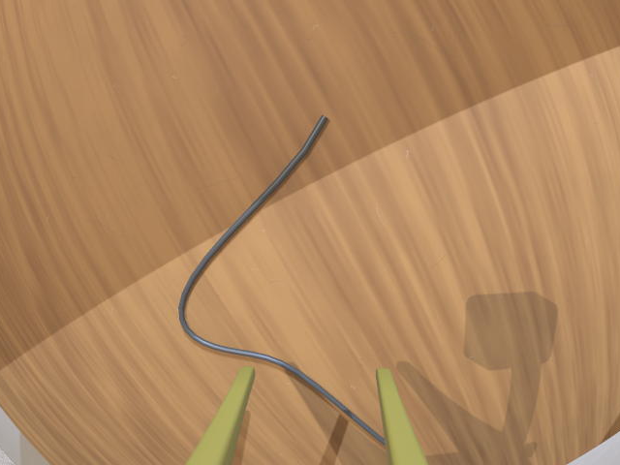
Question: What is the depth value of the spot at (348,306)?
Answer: Approximately 16 centimetres.

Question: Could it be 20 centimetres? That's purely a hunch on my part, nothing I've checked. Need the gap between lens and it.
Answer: Approximately 16 centimetres.

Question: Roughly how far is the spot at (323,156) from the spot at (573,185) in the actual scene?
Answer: Approximately 13 centimetres.

